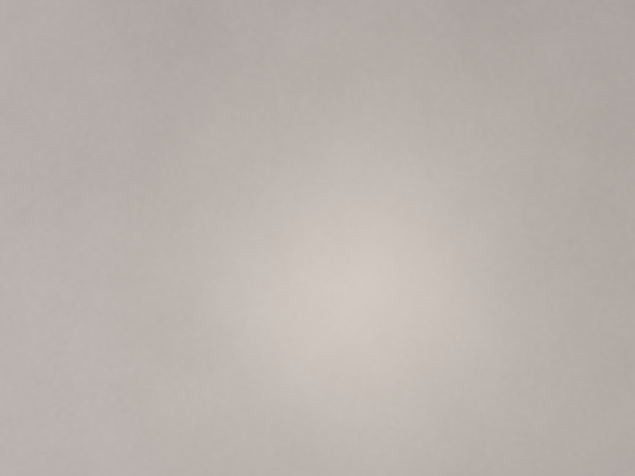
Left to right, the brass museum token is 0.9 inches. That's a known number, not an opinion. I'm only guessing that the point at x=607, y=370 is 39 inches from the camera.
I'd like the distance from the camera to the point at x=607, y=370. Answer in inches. 7.6
